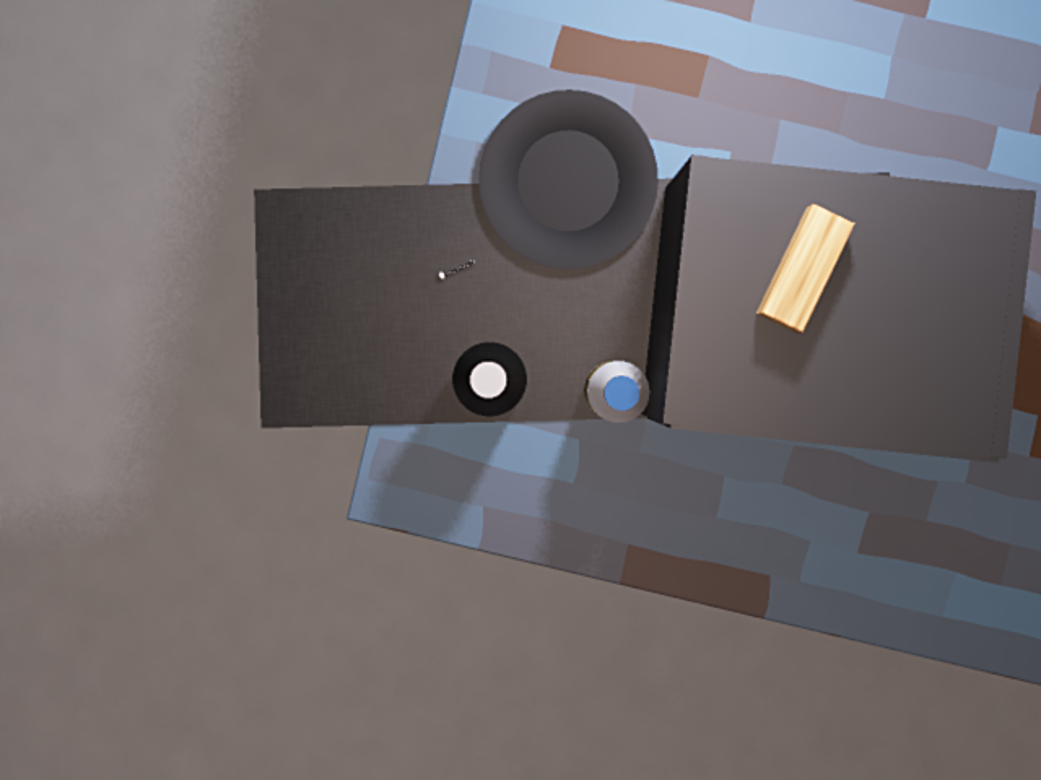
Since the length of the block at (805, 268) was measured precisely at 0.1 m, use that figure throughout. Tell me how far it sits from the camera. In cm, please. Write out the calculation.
Actual size ≈ 10.0 cm (from the question)
Edges: (778, 324), (832, 213)
Size in the image = sqrt((832 - 778)^2 + (324 - 213)^2) = 123 px
Focal length ≈ 1610 px
Depth = focal length * actual size / size in the image = 1610 * 10.0 / 123 = 130.9 cm
